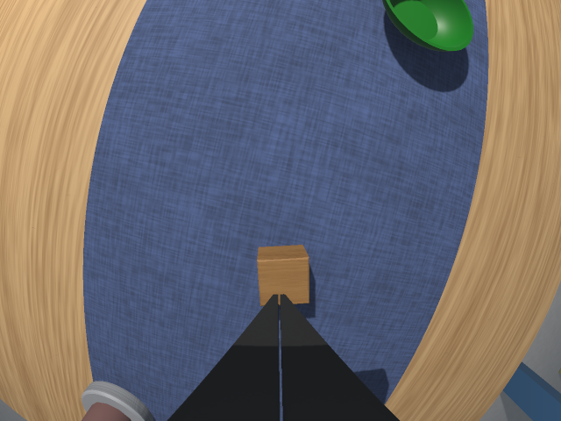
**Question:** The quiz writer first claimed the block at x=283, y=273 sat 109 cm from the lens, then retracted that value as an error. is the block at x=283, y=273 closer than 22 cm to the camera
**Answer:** Yes.

